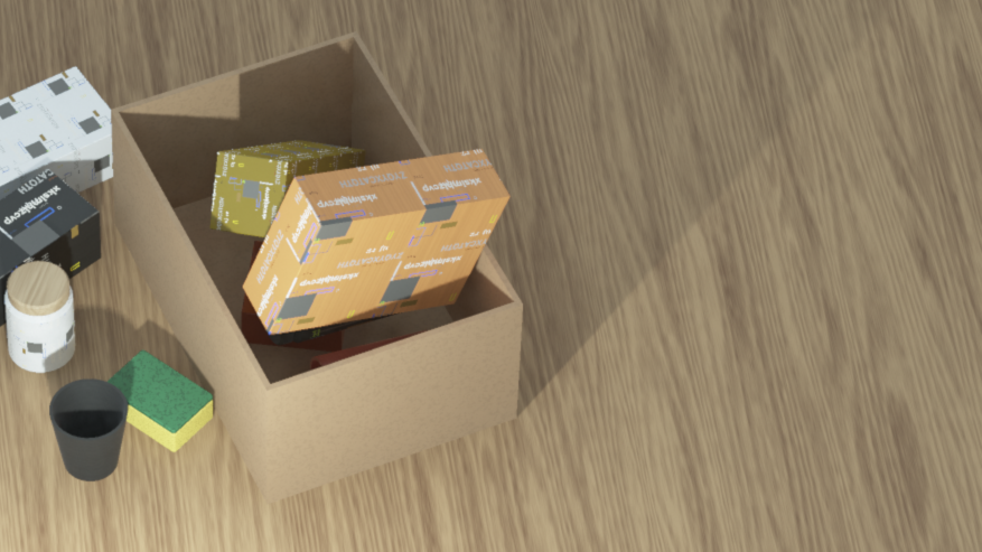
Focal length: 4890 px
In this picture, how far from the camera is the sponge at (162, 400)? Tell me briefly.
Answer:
Roughly 4.65 m from the viewpoint.
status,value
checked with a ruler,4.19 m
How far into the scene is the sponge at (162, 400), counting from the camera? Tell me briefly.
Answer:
According to the information above, 4.19 m.
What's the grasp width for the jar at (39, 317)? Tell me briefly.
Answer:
0.06 m
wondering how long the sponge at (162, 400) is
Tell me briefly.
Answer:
0.09 m end to end.
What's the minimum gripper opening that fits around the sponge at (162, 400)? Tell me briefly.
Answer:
0.06 m wide.
